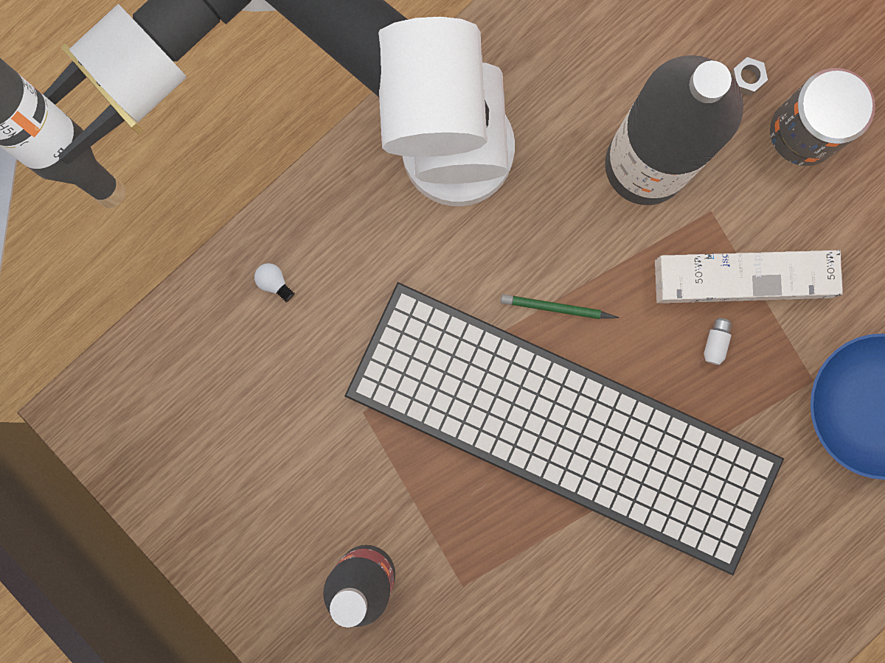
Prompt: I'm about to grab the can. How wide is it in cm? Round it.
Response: around 7 cm

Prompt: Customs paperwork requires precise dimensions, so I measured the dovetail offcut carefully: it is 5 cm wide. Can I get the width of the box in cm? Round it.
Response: around 5 cm

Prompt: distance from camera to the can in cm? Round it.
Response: around 116 cm

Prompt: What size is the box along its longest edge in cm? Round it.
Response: around 19 cm

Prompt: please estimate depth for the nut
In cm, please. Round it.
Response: around 126 cm

